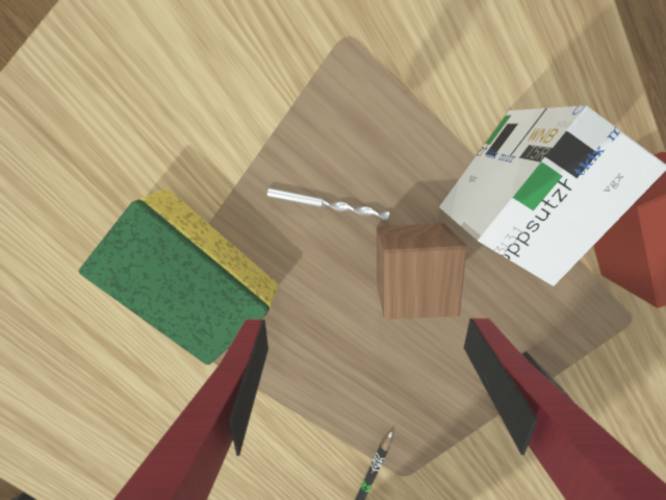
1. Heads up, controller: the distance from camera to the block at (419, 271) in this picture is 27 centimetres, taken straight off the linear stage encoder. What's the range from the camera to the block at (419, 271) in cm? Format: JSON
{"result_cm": 27}
